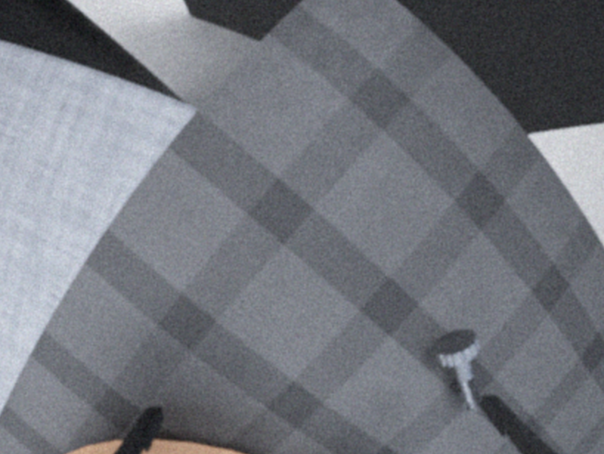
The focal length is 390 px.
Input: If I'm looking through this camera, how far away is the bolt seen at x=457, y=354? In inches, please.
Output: about 5.4 in
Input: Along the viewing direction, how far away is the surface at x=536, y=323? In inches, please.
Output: about 6.3 in
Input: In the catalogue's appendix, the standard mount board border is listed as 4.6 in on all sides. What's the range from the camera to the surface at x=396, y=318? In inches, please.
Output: about 6.1 in
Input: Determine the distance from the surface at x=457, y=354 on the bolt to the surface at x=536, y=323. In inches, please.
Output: about 2.2 in
